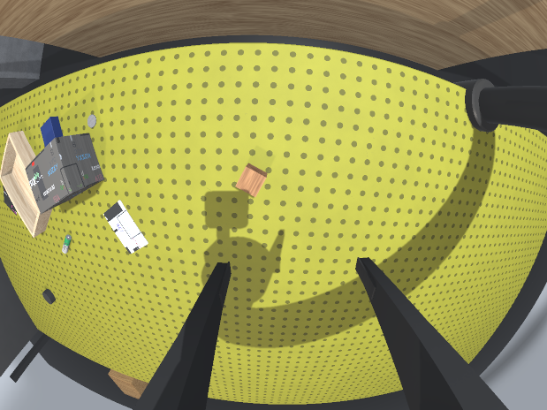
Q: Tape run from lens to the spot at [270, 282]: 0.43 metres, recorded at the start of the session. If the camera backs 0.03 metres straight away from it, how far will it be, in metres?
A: 0.46
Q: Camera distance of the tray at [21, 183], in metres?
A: 0.362
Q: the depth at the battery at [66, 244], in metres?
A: 0.401
